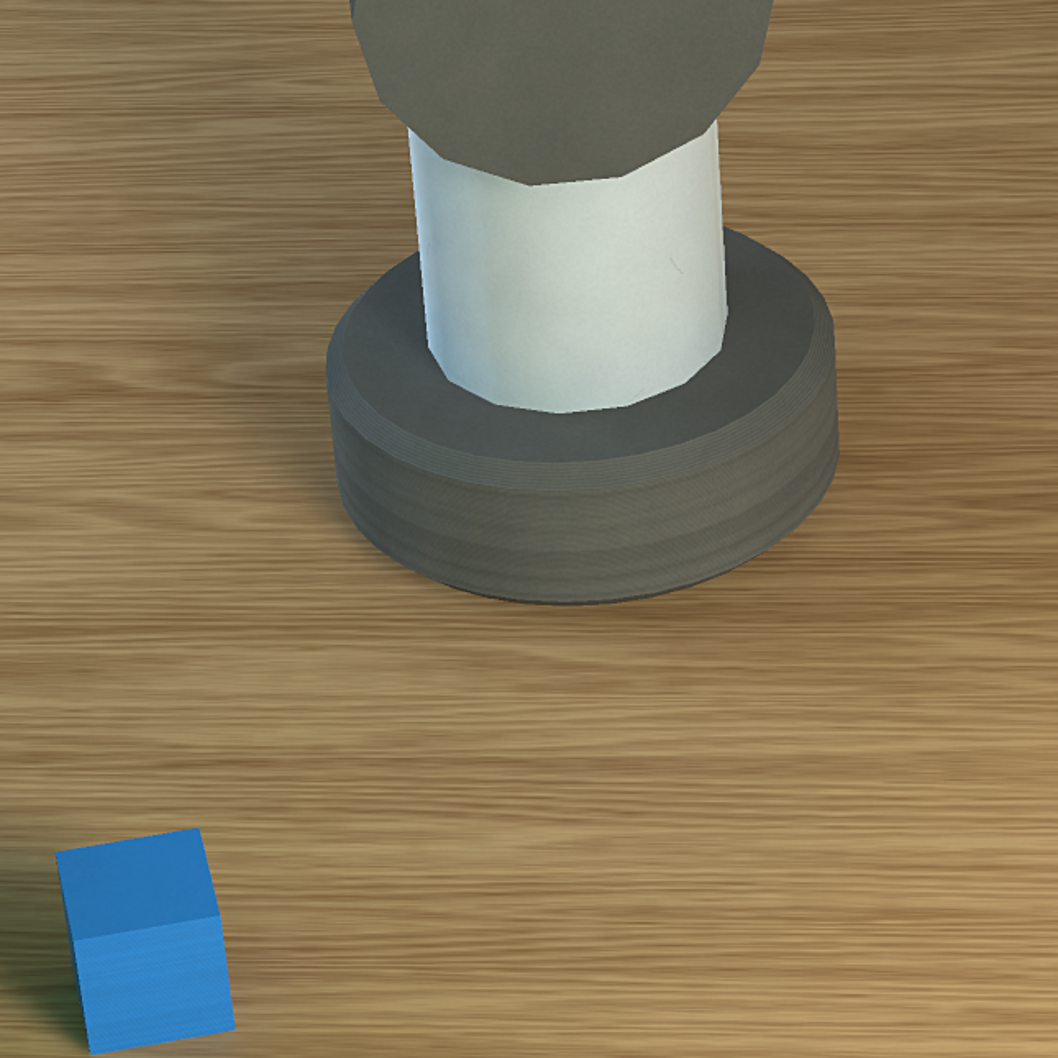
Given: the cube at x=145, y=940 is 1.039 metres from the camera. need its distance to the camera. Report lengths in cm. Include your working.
Distance from the camera ≈ 103.9 cm (given)
Answer: 103.9 cm
